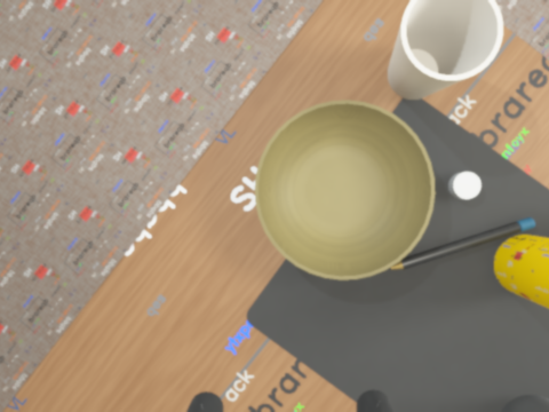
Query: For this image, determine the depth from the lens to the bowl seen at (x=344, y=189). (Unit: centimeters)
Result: 34.7 centimeters.
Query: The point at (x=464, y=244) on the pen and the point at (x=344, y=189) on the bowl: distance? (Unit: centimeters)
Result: 11.5 centimeters.
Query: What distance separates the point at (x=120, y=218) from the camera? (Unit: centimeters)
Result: 128.5 centimeters.
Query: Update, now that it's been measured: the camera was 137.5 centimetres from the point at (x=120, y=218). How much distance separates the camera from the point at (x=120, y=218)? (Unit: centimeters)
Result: 137.5 centimeters.
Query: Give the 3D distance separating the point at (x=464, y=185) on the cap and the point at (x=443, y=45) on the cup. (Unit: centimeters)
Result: 12.8 centimeters.
